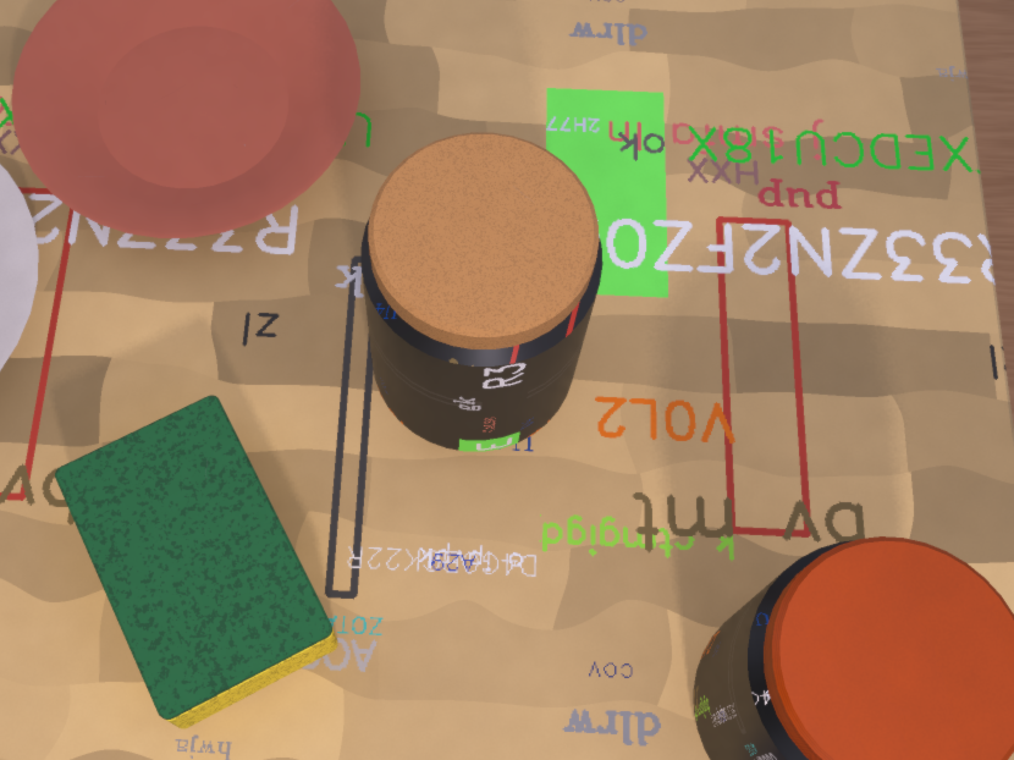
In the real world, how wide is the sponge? Roughly 7.1 cm.
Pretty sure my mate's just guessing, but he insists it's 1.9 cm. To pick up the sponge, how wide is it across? My estimate is 7.1 cm.
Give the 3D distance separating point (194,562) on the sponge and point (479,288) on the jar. It's about 15.7 cm.
